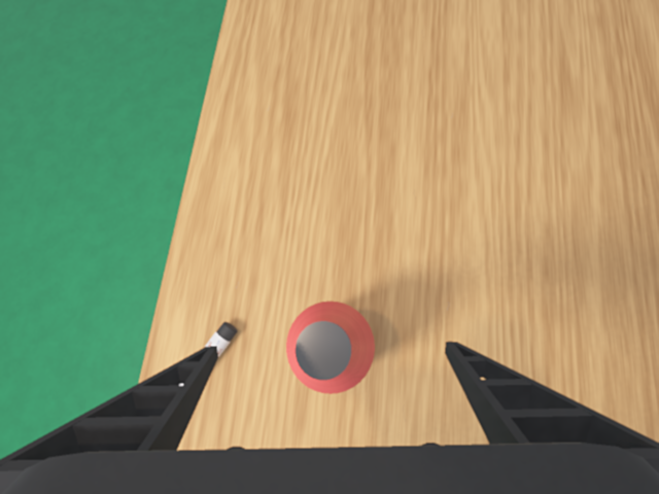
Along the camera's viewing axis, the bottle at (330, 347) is 0.171 m out.
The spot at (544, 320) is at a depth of 0.294 m.
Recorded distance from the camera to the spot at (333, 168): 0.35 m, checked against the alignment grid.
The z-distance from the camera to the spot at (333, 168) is 0.35 m.
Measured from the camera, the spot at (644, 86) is 0.341 m away.
